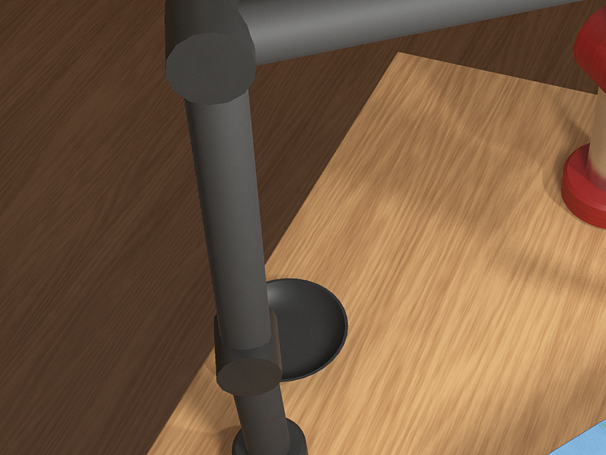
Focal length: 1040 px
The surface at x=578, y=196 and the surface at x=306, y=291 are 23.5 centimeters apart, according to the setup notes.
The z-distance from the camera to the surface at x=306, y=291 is 82.4 centimeters.
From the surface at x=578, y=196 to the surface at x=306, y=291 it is 23.5 centimeters.
